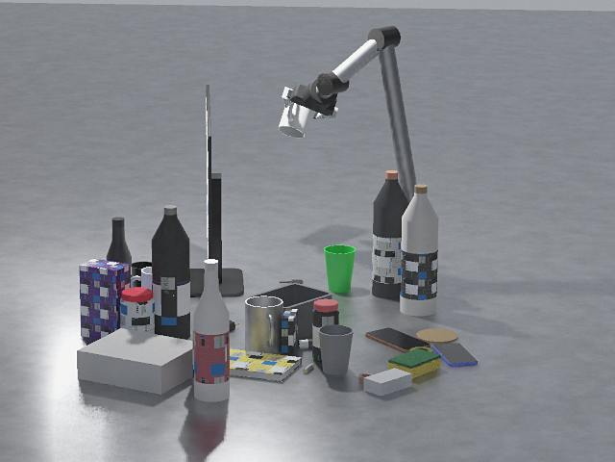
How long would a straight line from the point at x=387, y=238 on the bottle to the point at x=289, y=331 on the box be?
around 0.5 m

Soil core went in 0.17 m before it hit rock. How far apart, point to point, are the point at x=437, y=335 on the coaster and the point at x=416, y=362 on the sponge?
around 0.28 m

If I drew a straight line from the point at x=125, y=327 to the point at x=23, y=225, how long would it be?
around 1.1 m

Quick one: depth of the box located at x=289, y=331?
around 5.09 m

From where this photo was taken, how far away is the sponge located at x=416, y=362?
around 4.95 m

